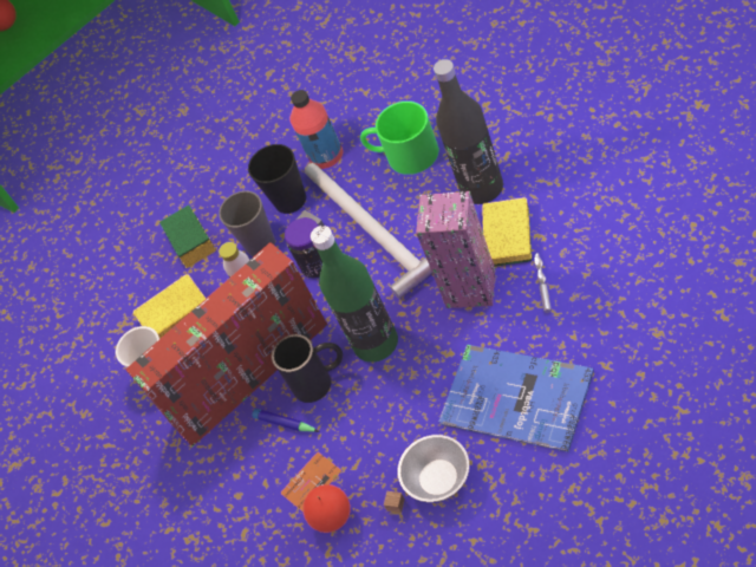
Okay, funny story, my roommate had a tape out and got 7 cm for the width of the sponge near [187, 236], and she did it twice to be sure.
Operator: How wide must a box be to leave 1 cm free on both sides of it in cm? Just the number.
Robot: 9
